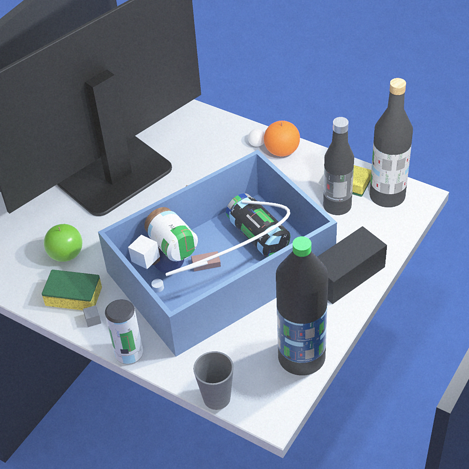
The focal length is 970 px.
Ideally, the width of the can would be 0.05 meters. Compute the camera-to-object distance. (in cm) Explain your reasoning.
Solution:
True span: about 5.2 cm
Opposite edges: (110, 335), (138, 328)
Span in the image = sqrt((138 - 110)^2 + (335 - 328)^2) = 29 px
Depth = focal length * true span / span in the image = 970 * 5.2 / 29 = 173.9 cm
